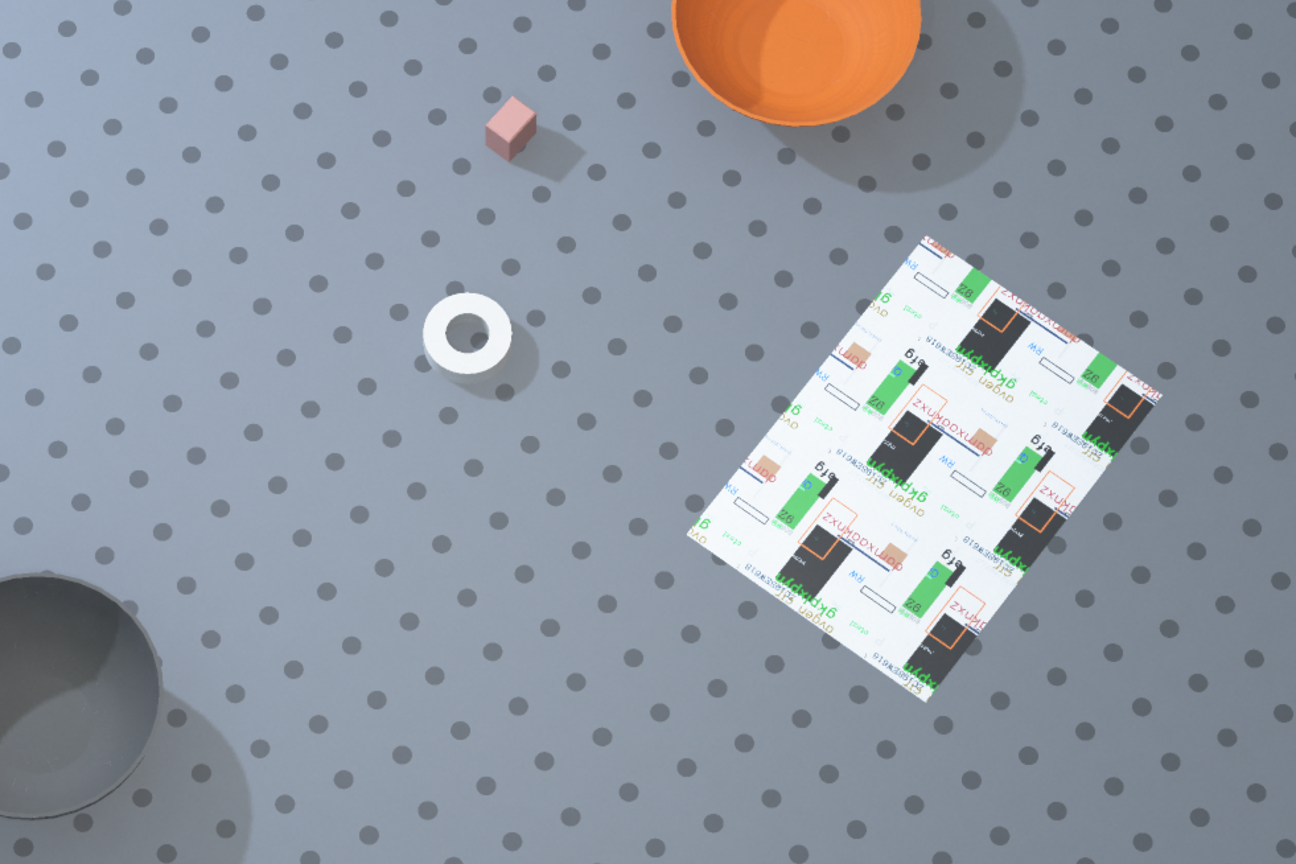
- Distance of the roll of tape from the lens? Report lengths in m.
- 3.28 m
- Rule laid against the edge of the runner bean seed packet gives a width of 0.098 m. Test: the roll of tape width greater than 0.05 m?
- yes
